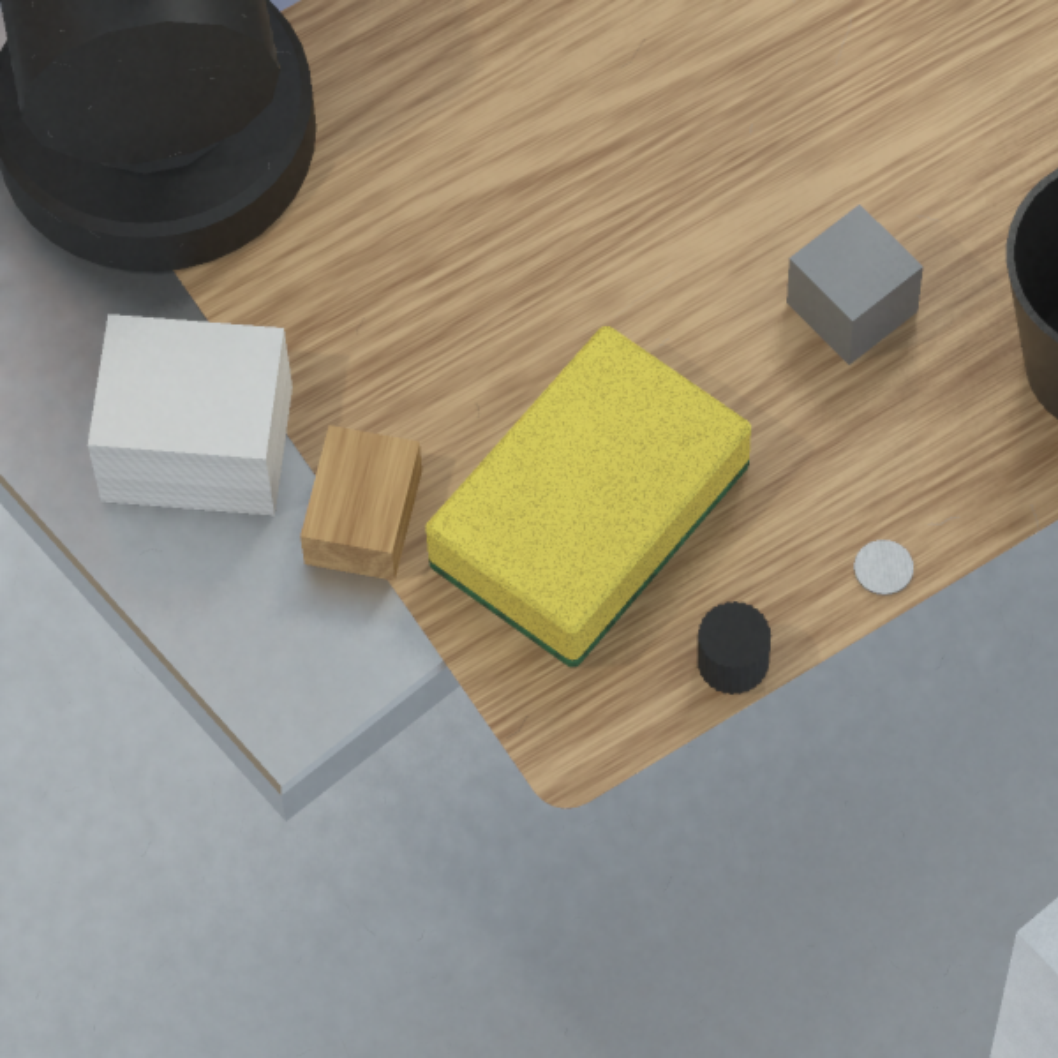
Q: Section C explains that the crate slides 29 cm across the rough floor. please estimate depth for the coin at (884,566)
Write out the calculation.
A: Physical size ≈ 2.2 cm
Edges: (854, 567), (912, 567)
Size in the image = 912 - 854 = 58 px
Focal length ≈ 4580 px
Depth = focal length · physical size / size in the image = 4580 · 2.2 / 58 = 173.7 cm
